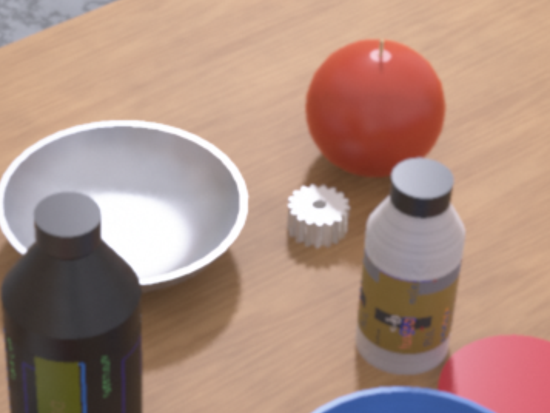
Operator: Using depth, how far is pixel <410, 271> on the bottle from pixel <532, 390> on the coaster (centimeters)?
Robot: 9.7 centimeters
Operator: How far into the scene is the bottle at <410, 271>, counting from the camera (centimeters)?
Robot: 91.2 centimeters
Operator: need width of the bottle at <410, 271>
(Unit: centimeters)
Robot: 4.8 centimeters
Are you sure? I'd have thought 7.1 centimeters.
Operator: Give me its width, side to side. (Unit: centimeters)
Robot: 4.8 centimeters
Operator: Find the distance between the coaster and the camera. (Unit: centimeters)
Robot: 95.1 centimeters
